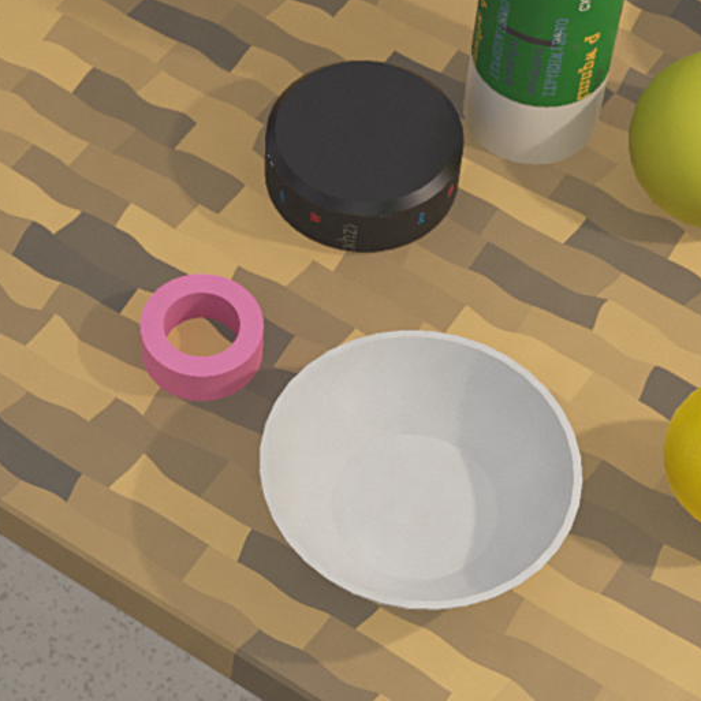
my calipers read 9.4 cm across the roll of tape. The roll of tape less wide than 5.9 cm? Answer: No.
